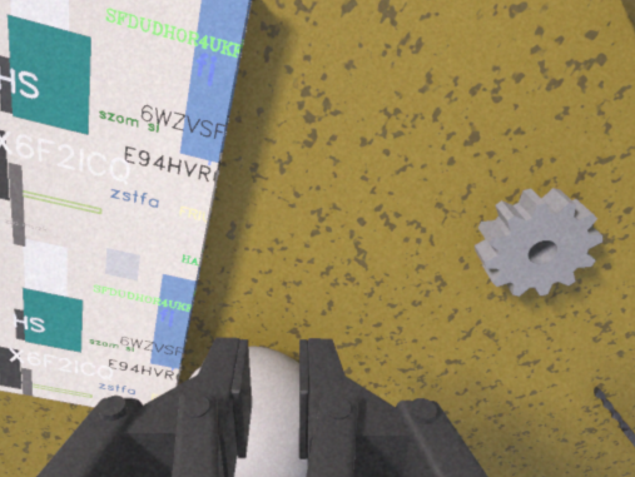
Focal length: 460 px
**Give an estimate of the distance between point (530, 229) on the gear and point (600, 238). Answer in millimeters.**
24 mm

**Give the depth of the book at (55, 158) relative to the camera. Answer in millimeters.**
136 mm

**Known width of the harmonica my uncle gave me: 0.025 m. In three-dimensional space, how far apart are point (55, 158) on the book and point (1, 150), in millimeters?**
16 mm

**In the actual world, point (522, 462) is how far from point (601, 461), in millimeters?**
39 mm

